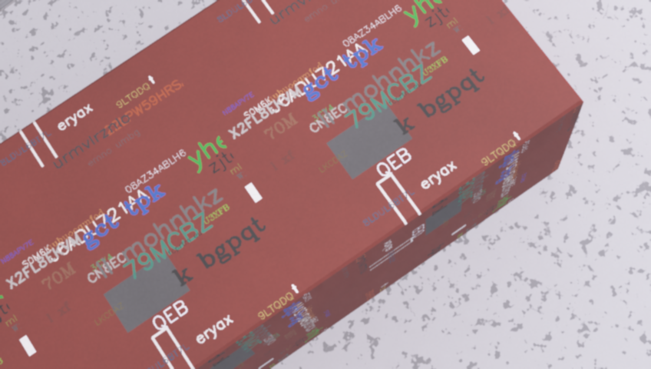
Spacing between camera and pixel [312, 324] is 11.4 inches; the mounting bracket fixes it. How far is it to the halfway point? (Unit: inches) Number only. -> 5.7
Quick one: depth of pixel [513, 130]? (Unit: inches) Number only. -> 10.3
